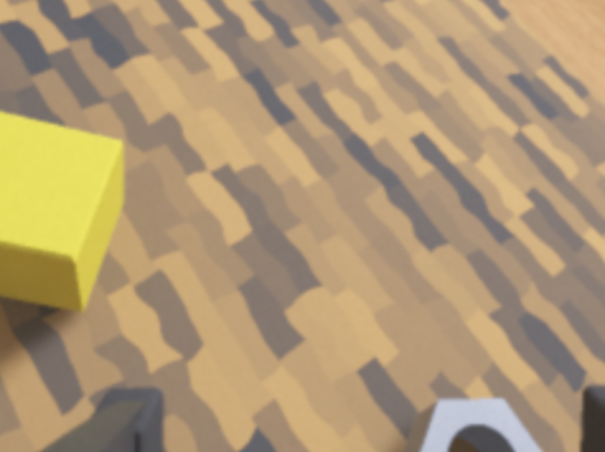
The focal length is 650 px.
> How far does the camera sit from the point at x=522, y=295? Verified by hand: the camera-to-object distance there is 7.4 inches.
The camera is 7.4 inches from the point at x=522, y=295.
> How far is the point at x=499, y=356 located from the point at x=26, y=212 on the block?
Straight line: 4.8 inches.
